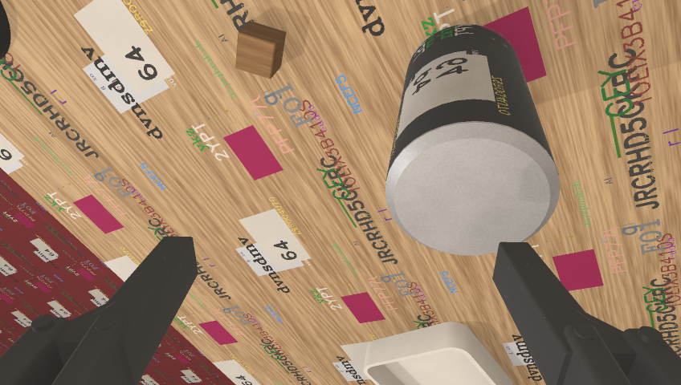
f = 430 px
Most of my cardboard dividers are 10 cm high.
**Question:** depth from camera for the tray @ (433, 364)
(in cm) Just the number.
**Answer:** 44.8

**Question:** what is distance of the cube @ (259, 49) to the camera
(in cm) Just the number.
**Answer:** 25

